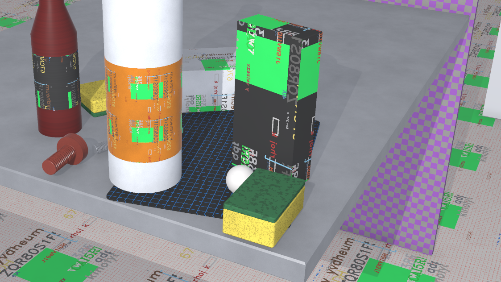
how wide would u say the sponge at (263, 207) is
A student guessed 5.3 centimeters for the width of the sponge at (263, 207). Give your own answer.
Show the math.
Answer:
Distance from the camera ≈ 76.2 cm
Edge pixels: (230, 196), (296, 216)
Size in the image = √((296 − 230)² + (216 − 196)²) = 69 px
Focal length ≈ 720 px
Actual size = distance from the camera × size in the image / focal length = 76.2 × 69 / 720 = 7.3 cm
